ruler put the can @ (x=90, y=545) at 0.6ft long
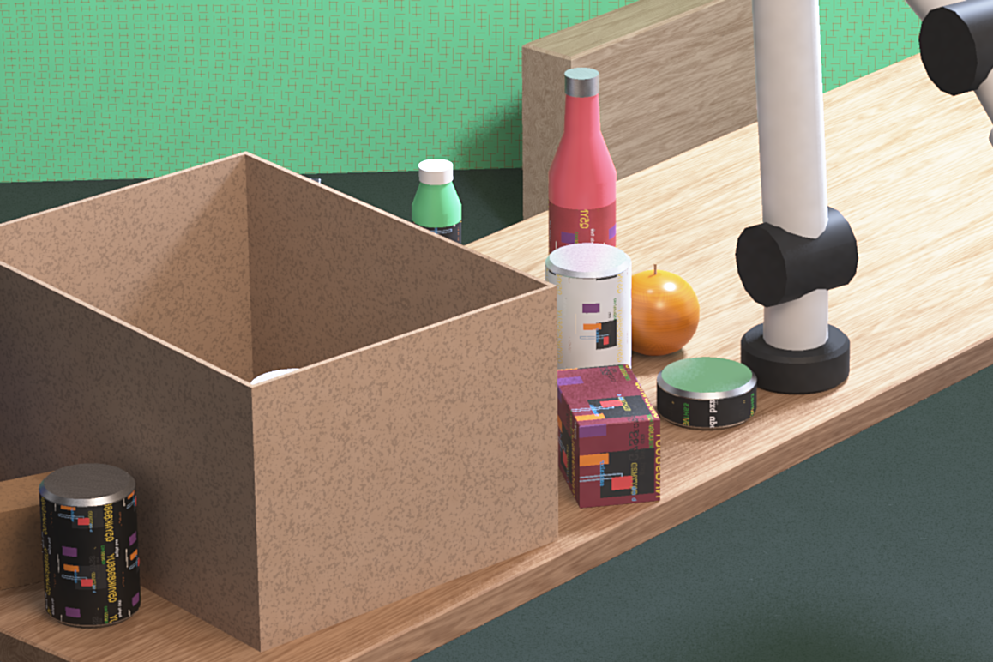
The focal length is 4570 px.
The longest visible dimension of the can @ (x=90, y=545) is 0.6ft.
